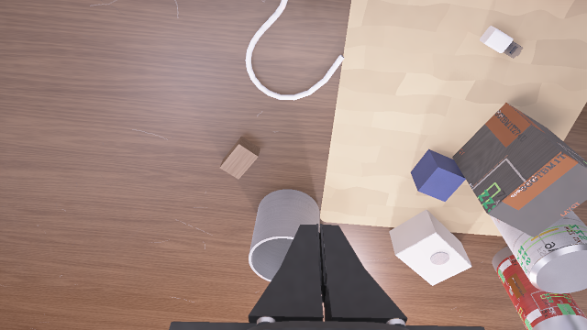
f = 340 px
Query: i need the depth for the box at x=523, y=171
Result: Around 0.301 meters.
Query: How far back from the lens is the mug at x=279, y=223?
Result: Around 0.387 meters.
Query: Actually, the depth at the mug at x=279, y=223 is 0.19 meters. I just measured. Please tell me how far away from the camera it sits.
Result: 0.19 meters.
